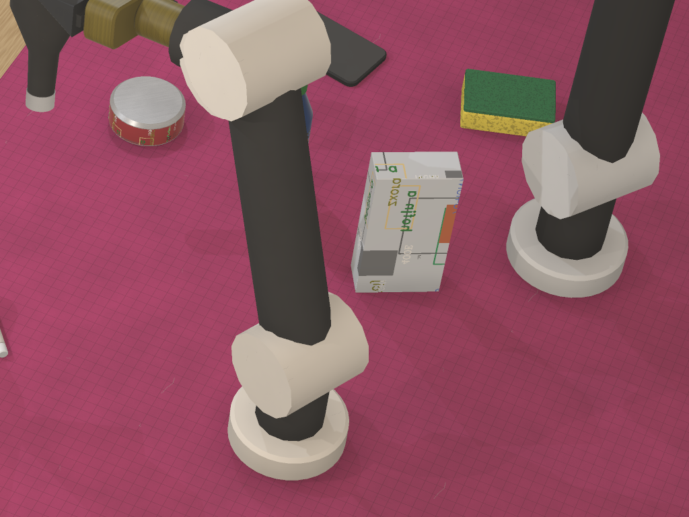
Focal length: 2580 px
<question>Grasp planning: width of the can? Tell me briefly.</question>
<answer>Just about 0.08m.</answer>
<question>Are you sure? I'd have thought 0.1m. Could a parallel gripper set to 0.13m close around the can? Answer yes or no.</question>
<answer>Yes.</answer>
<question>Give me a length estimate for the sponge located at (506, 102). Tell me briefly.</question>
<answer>Around 0.11m, longest side.</answer>
